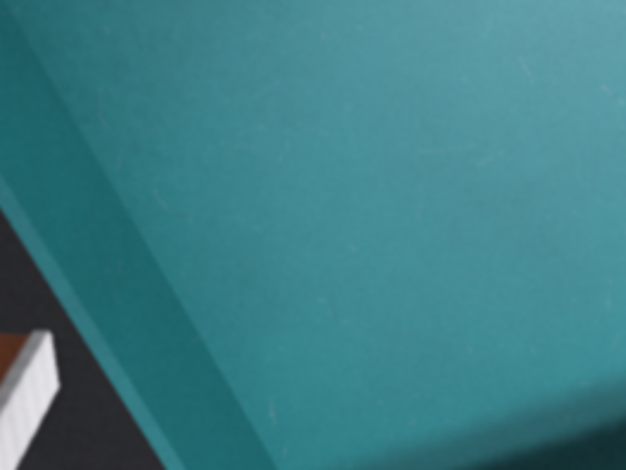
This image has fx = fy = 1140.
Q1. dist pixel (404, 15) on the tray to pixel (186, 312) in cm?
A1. 8.1

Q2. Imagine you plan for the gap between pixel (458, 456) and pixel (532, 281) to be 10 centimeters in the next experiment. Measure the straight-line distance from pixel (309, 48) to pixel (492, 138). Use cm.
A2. 4

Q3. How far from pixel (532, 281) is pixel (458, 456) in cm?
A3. 4.9

